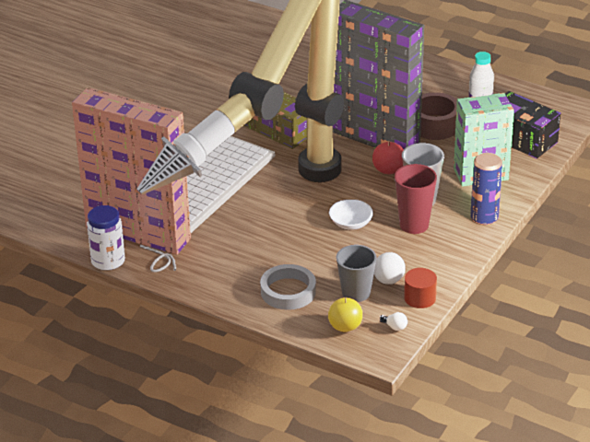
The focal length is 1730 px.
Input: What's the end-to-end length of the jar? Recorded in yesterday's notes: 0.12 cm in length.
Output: I think there's been a mix-up: it looks like 0.12 m, not 0.12 cm.
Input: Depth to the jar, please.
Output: Approximately 3.1 m.
